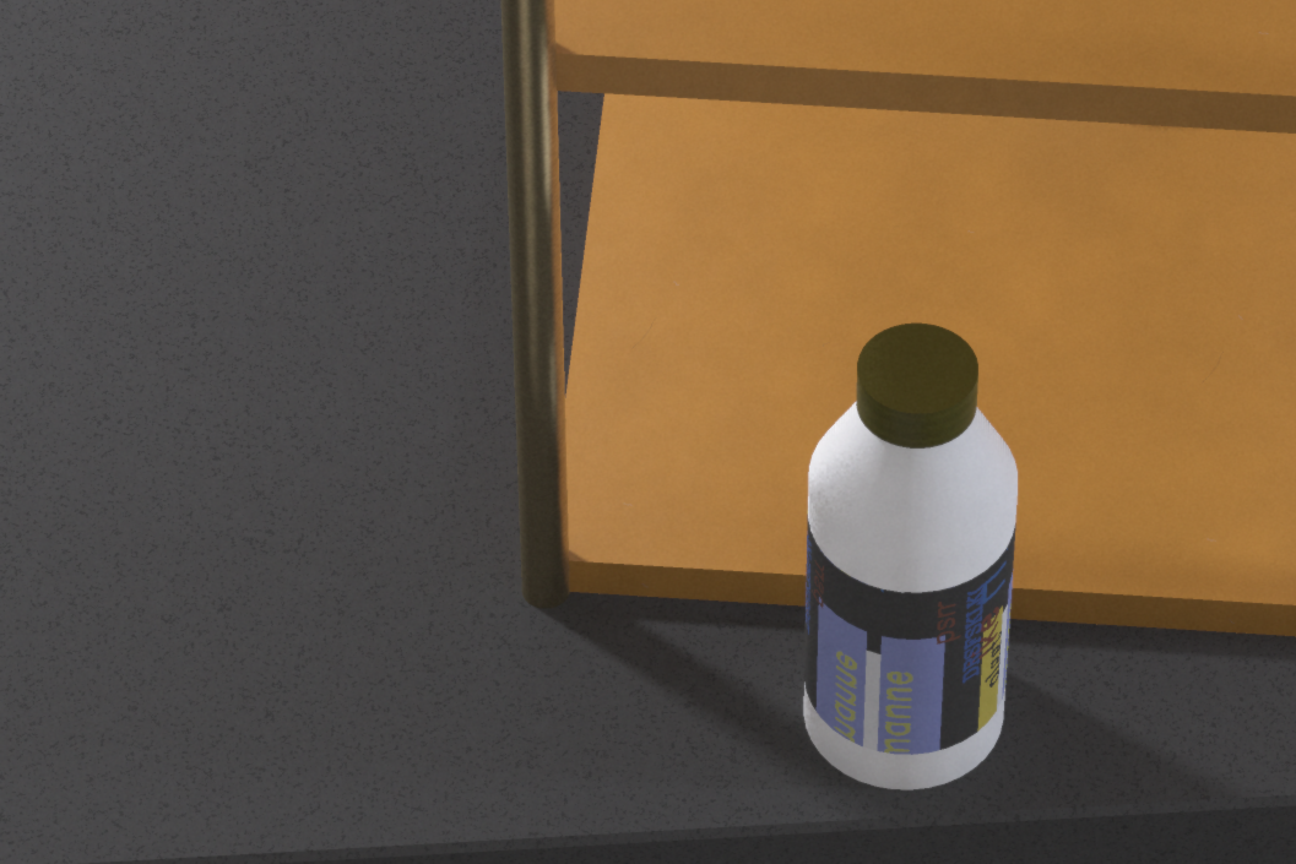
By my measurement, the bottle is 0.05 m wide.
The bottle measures 0.05 m across.
